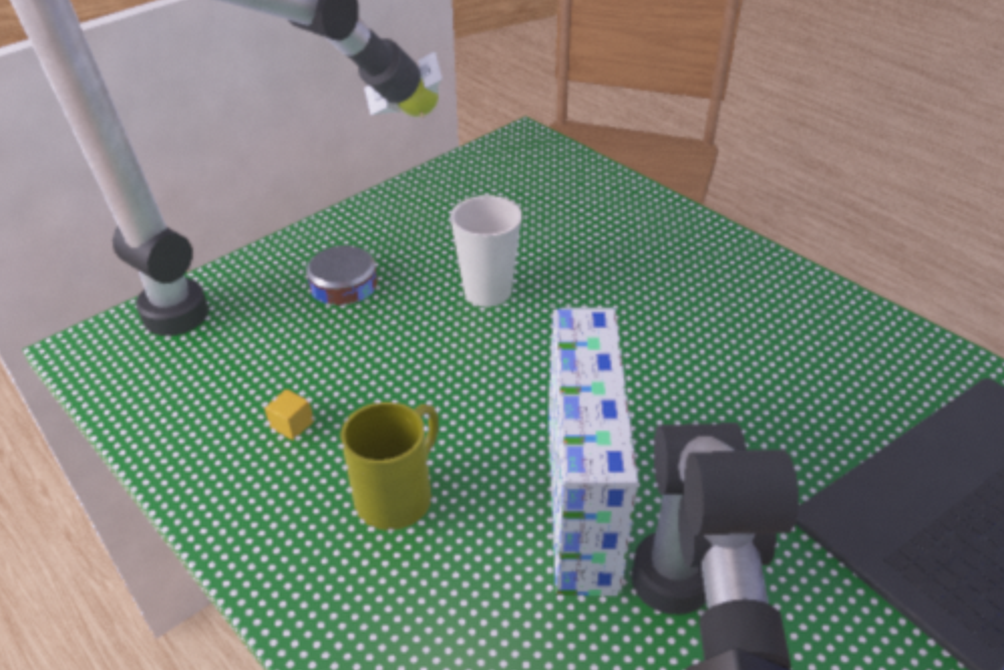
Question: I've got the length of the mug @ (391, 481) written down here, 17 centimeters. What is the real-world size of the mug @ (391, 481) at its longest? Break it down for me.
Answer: True span = 17.0 cm (as stated)
No estimate is needed, so the answer is 17.0 cm.
